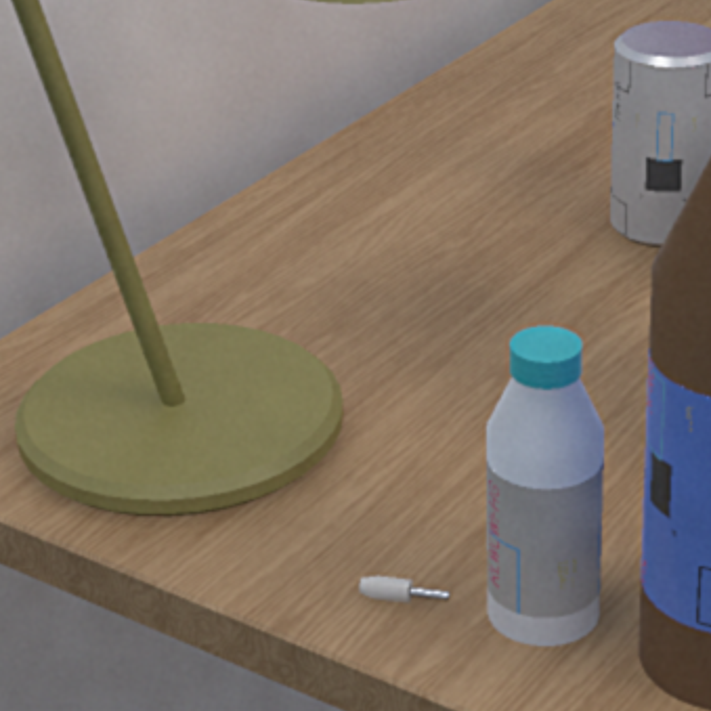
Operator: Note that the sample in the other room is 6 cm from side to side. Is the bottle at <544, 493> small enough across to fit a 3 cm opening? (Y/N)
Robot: N
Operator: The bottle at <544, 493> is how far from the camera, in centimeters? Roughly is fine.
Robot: It's 85 cm away.
